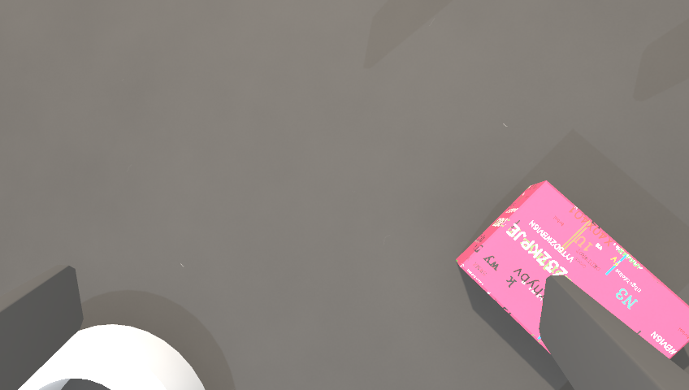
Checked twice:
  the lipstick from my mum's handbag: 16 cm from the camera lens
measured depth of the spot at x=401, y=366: 20 cm
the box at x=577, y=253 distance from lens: 16 cm
